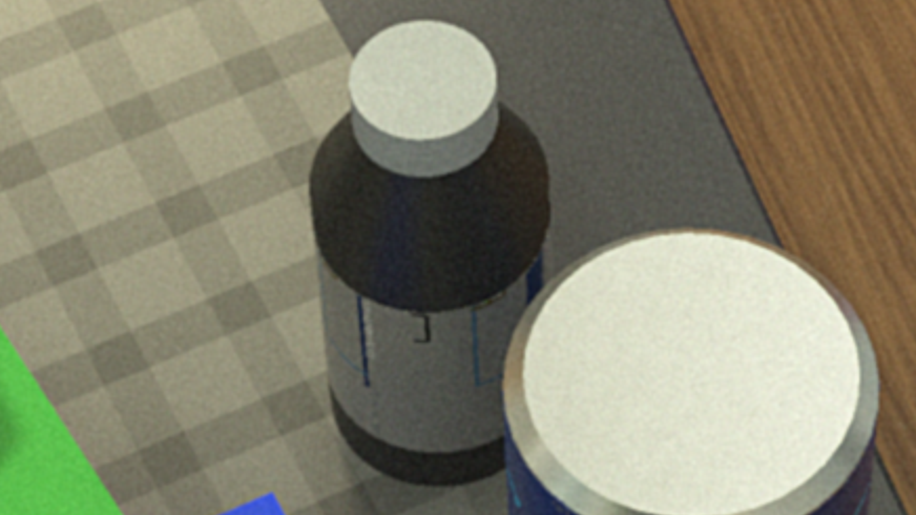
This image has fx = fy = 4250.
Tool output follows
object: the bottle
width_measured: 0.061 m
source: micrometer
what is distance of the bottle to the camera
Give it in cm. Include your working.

Real size = 6.1 cm (as stated)
Edges: (315, 257), (548, 250)
Size in the image = √((548 − 315)² + (257 − 250)²) = 233 px
Depth = focal length × real size / size in the image = 4250 × 6.1 / 233 = 111.3 cm
